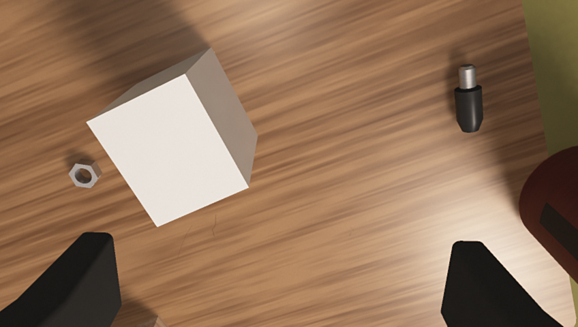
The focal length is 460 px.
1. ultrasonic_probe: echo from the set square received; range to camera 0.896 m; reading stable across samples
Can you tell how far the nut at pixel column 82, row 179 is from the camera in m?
0.298 m
